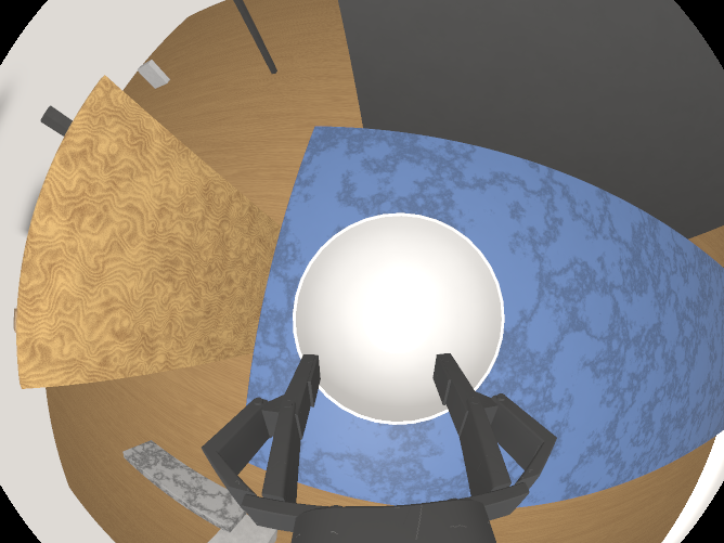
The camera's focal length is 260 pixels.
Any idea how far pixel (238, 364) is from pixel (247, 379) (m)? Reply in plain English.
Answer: Somewhere around 0.09 m.
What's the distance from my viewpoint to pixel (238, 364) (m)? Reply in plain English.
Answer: Its depth is about 1.15 m.
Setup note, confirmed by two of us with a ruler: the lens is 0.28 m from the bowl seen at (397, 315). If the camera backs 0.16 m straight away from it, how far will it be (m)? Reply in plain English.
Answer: That would be 0.44 m.
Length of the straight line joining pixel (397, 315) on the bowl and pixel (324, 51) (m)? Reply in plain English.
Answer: I get 2.12 m.
